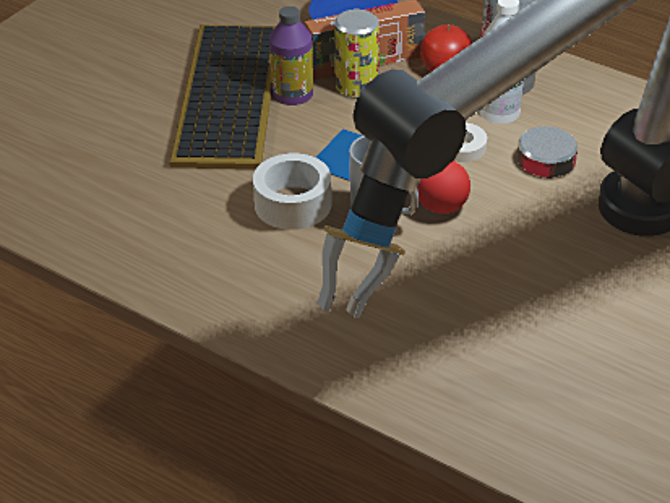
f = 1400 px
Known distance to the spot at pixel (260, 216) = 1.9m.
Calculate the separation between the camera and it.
1.9m.

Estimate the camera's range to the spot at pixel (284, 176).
1.9m.

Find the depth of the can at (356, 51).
2m.

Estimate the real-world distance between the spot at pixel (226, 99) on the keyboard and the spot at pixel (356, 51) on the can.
0.2m.

